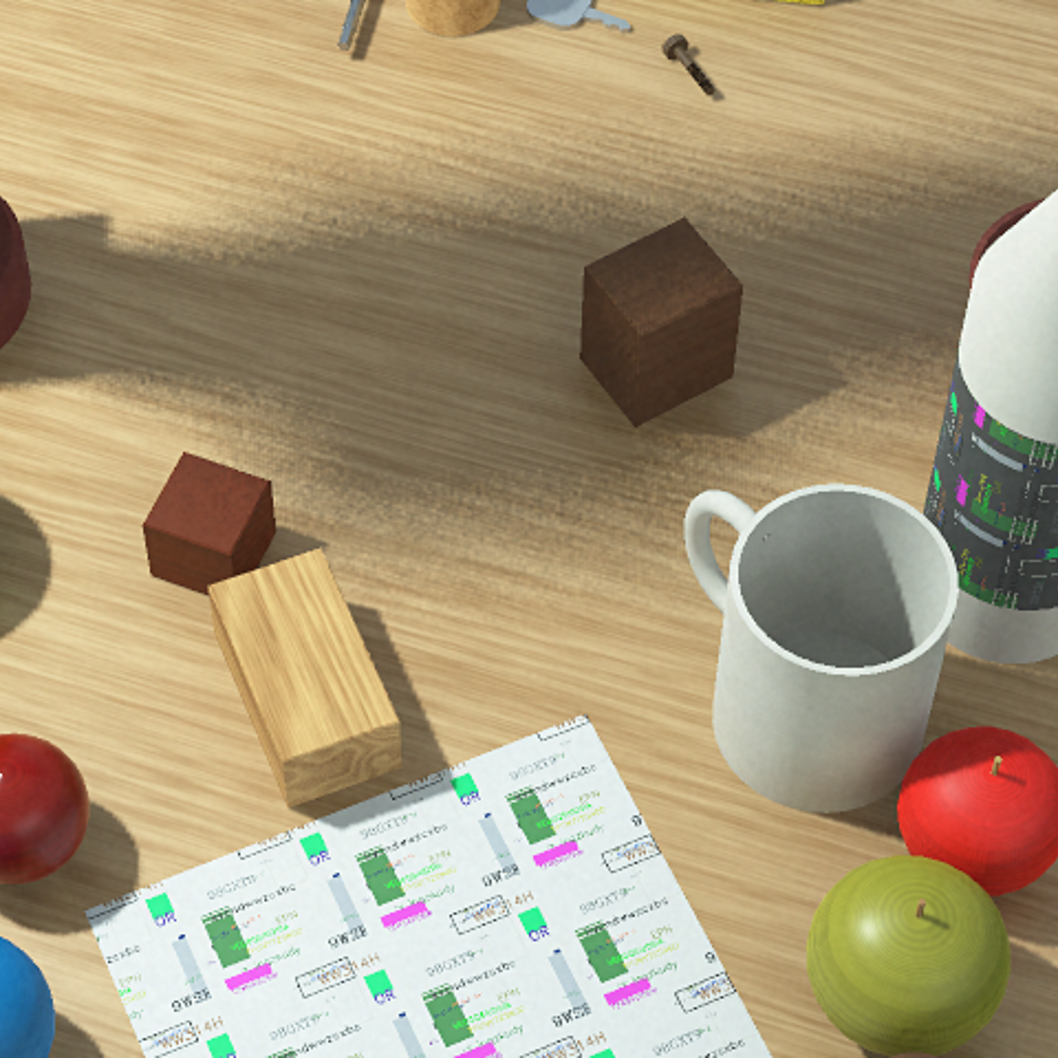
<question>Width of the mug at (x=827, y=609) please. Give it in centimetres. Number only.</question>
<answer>8.6</answer>
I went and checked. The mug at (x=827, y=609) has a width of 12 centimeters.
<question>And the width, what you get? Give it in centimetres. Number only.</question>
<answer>12</answer>
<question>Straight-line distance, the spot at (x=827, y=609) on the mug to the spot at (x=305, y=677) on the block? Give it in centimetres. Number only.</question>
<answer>28.9</answer>
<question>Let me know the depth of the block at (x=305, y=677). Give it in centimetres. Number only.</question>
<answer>160.7</answer>
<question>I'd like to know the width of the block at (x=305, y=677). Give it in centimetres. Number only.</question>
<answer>7.2</answer>
